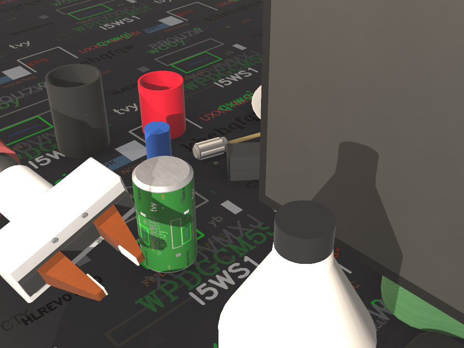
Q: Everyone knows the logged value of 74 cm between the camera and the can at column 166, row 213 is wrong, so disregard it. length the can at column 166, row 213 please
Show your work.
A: Distance from the camera ≈ 70.1 cm
Opposite edges: (161, 156), (169, 272)
Span in pixels = sqrt((169 - 161)^2 + (272 - 156)^2) = 116 px
Focal length ≈ 630 px
True span = distance from the camera * span in pixels / focal length = 70.1 * 116 / 630 = 12.9 cm
